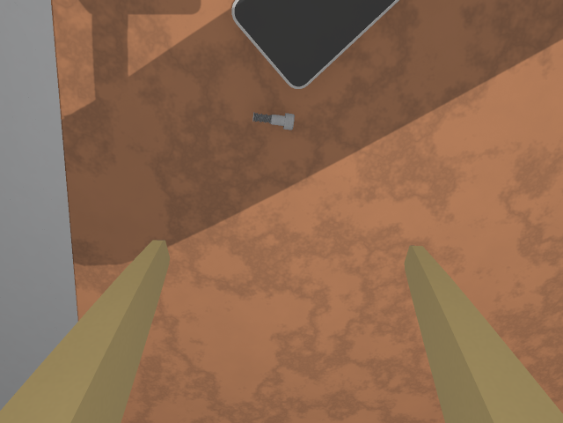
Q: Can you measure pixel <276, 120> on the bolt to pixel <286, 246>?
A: 122 mm.
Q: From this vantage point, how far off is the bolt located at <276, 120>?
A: 280 mm.
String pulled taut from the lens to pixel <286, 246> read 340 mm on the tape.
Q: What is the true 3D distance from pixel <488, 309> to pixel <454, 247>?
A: 94 mm.
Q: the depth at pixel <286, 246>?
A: 340 mm.
